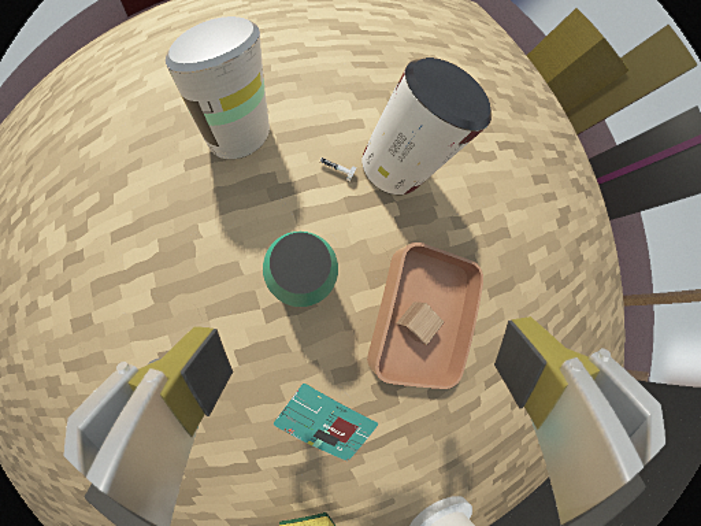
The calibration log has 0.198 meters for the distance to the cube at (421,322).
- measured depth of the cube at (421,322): 0.198 meters.
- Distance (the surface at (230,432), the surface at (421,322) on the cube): 0.204 meters.
